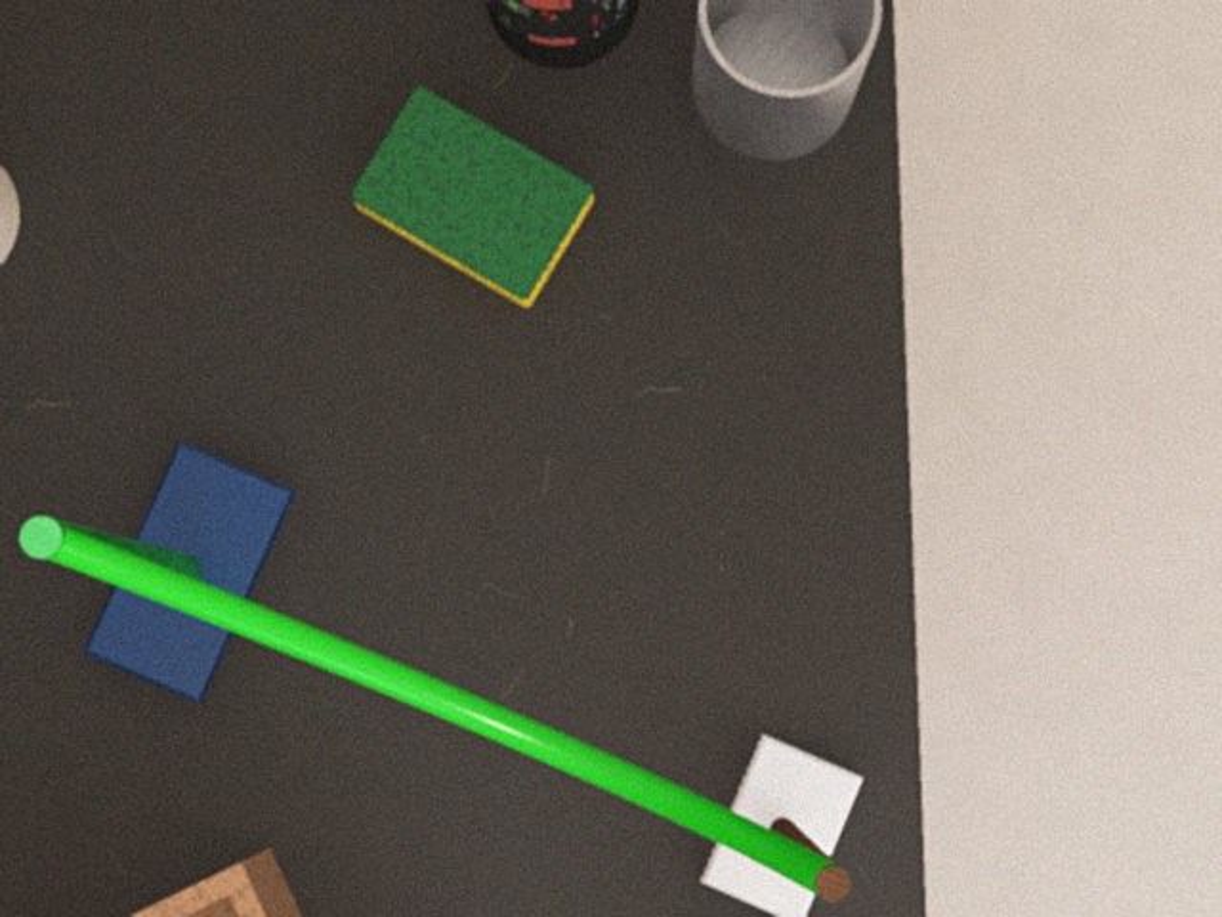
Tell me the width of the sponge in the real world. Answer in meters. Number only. 0.066
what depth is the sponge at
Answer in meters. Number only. 1.005
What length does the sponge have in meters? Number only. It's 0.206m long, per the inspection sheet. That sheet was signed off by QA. 0.206
